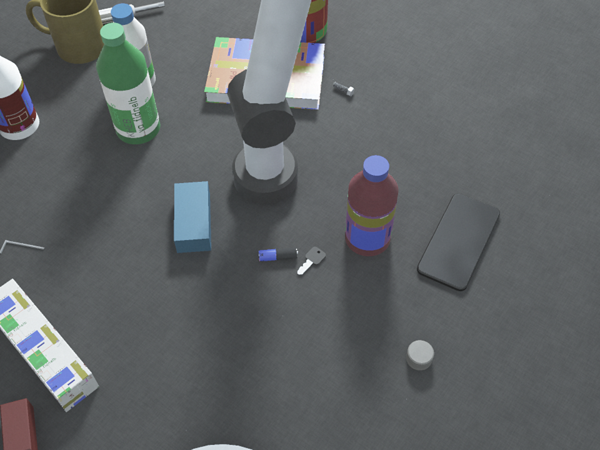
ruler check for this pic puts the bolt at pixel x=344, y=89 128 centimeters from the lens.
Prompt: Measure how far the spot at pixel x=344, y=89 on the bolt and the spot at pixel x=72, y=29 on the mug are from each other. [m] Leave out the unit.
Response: 0.446

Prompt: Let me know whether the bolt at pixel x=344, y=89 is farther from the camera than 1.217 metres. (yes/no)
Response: Yes.

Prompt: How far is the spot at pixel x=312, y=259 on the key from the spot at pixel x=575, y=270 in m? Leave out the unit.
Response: 0.367

